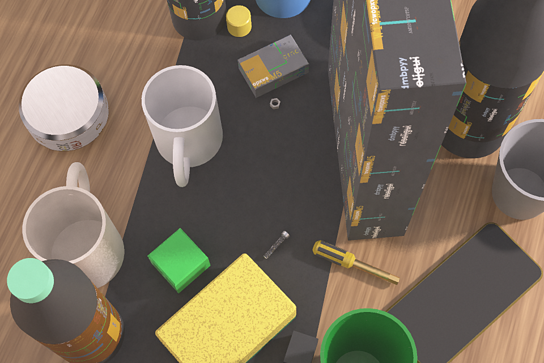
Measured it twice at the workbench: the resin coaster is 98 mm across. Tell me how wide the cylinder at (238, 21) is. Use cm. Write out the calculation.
Depth ~ 87.9 cm
Edges: (227, 22), (250, 20)
Span in the image = sqrt((250 - 227)**2 + (22 - 20)**2) = 23 px
Focal length ~ 840 px
Real span = depth * span in the image / focal length = 87.9 * 23 / 840 = 2.4 cm
